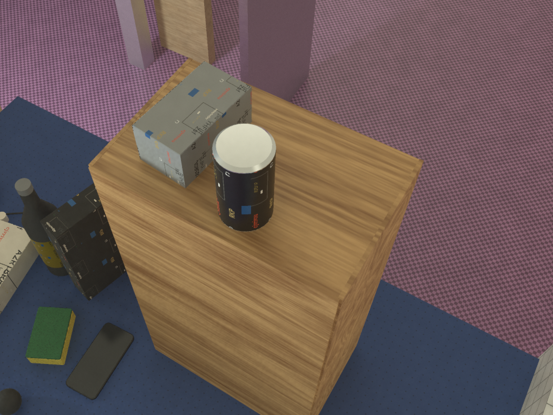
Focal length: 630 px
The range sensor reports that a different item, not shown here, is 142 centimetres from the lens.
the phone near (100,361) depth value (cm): 127
